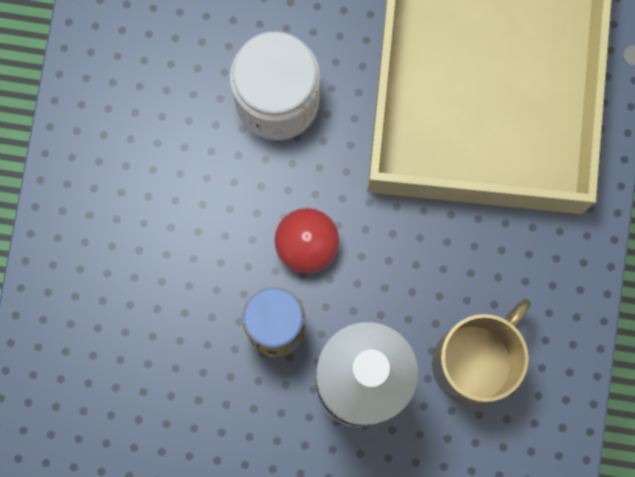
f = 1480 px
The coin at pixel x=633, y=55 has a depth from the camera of 1.56 meters.
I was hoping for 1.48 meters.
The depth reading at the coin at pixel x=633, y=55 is 1.56 meters.
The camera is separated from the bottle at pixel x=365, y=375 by 1.21 meters.
